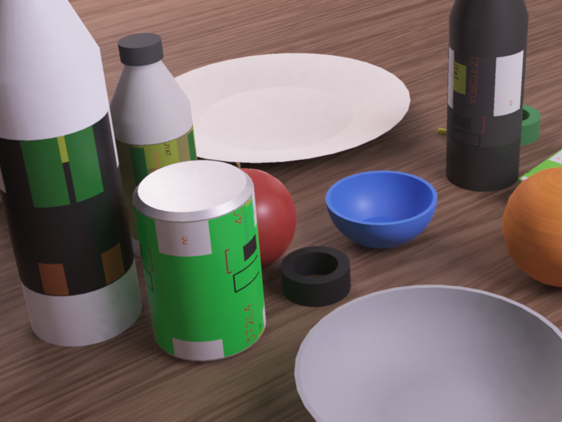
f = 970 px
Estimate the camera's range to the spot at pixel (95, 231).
Roughly 60.7 cm.
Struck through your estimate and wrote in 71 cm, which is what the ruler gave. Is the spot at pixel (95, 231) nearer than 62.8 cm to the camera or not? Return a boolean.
False
